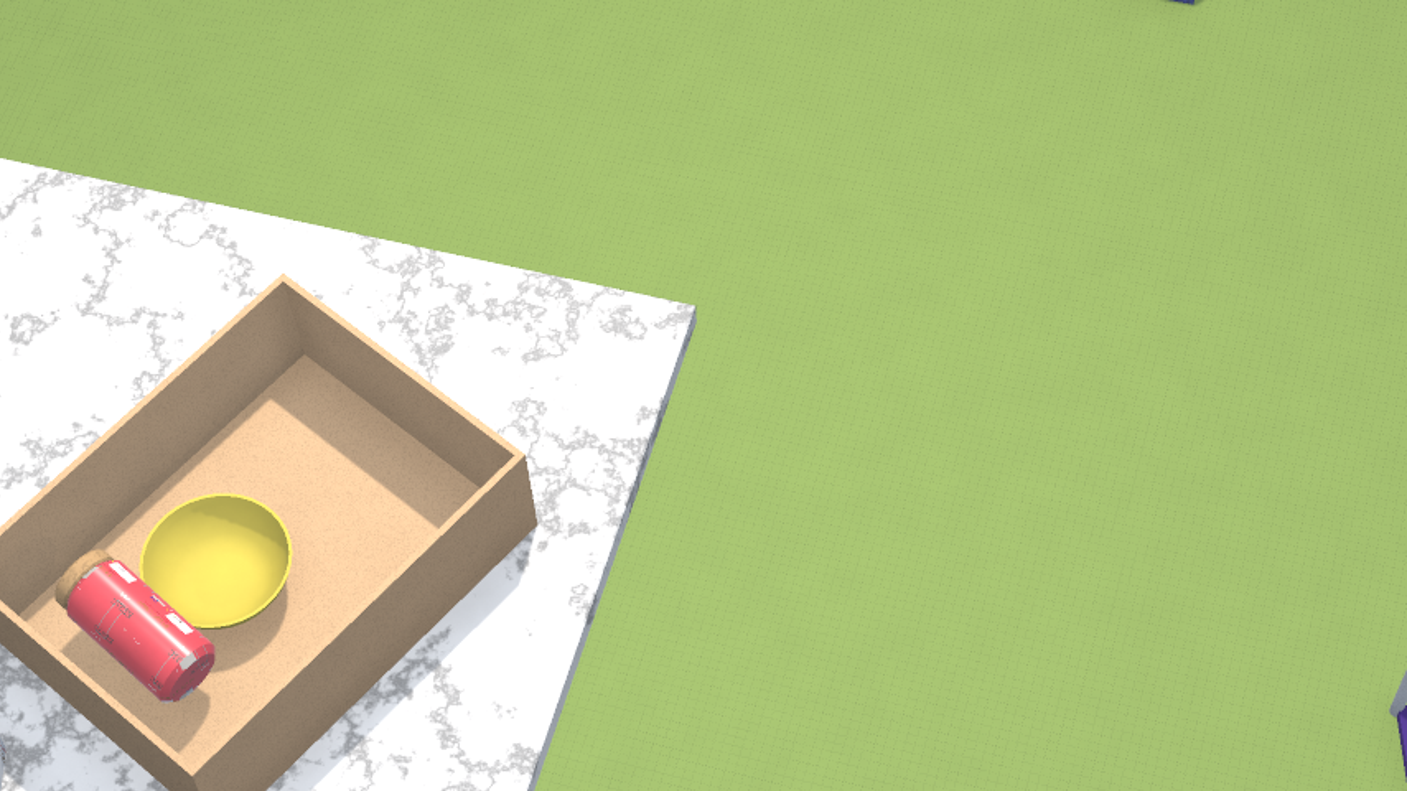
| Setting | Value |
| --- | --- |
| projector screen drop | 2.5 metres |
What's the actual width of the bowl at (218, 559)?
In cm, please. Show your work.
Depth ≈ 238.0 cm
Edge pixels: (171, 605), (269, 507)
Span in pixels = √((269 - 171)² + (605 - 507)²) = 139 px
Focal length ≈ 2670 px
True span = depth × span in pixels / focal length = 238.0 × 139 / 2670 = 12.4 cm
